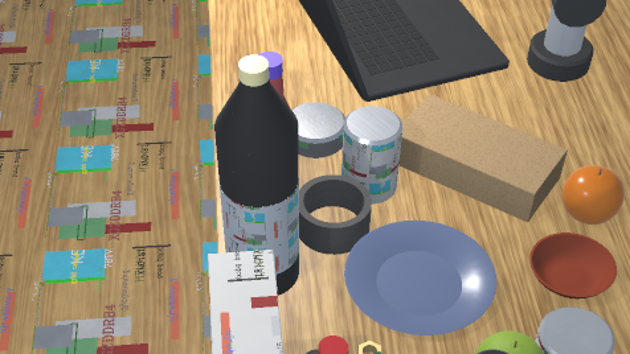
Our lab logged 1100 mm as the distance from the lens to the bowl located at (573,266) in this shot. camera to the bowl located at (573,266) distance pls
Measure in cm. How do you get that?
Distance from the camera = 110.0 cm (your figure)
So the depth is 110.0 cm.
